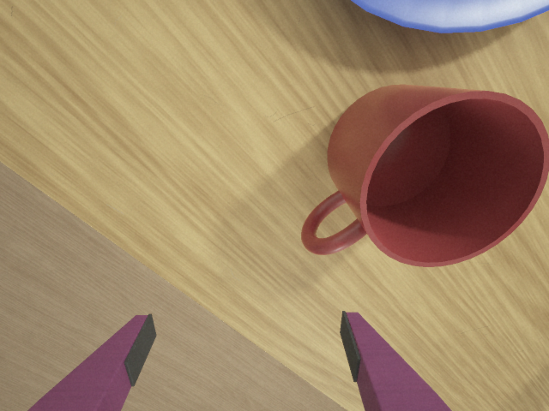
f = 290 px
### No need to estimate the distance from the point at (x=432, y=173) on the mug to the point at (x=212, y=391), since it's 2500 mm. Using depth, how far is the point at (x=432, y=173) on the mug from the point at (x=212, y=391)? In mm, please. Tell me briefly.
Straight line: 2500 mm.

